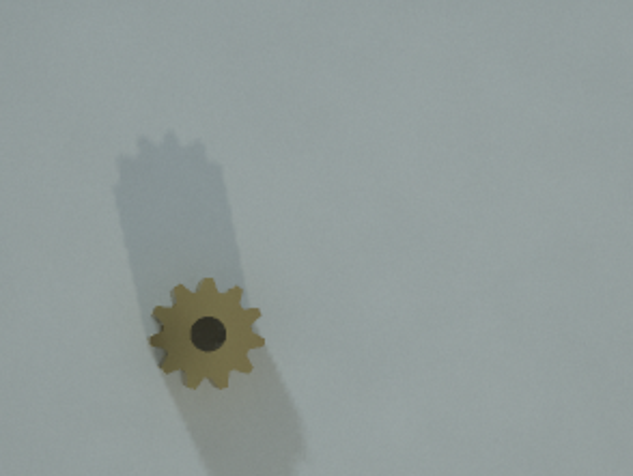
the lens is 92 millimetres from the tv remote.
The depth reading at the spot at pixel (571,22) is 254 millimetres.
